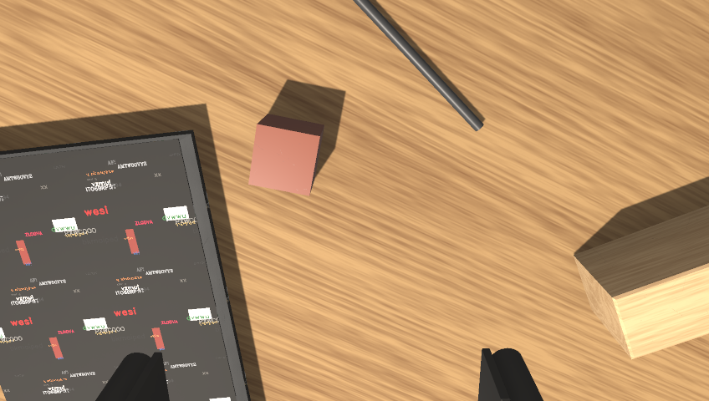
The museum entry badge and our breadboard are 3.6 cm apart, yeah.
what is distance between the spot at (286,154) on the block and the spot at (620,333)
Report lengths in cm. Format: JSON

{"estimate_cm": 20.3}

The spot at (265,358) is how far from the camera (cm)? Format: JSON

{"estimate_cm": 34.9}

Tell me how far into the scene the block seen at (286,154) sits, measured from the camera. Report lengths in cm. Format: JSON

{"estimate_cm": 27.1}

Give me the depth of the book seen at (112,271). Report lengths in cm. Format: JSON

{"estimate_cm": 30.1}

